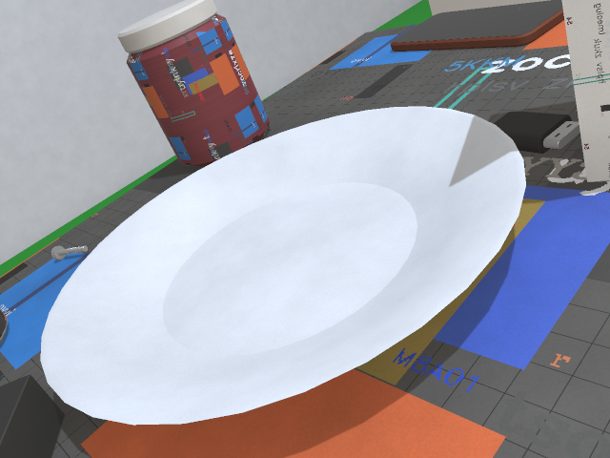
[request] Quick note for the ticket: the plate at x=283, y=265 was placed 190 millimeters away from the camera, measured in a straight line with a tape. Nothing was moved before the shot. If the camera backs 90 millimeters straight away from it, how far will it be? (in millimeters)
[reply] 280
